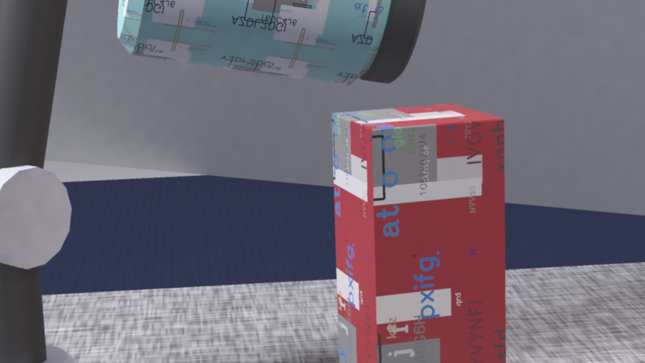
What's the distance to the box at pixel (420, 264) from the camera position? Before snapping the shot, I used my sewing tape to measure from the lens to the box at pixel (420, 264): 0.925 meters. 0.925 meters
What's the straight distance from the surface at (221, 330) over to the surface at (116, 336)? 0.091 meters
